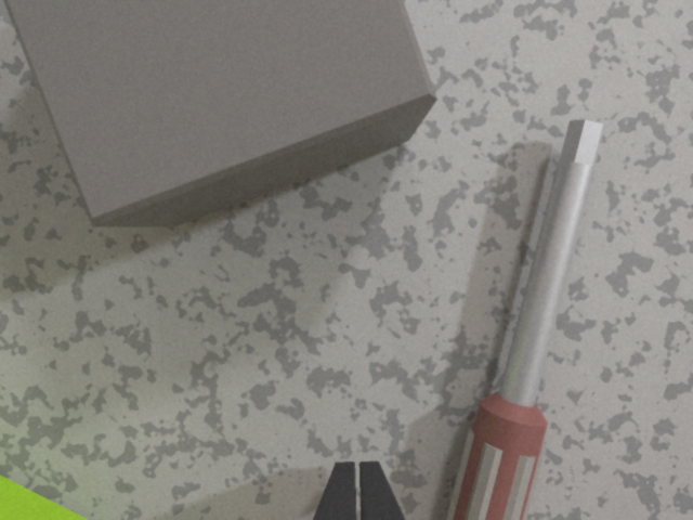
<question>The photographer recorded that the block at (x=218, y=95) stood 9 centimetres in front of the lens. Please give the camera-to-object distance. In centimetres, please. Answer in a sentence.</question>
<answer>The stated value is 9cm.</answer>
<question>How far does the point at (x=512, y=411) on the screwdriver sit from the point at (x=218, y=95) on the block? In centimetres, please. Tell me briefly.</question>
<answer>9.5cm</answer>
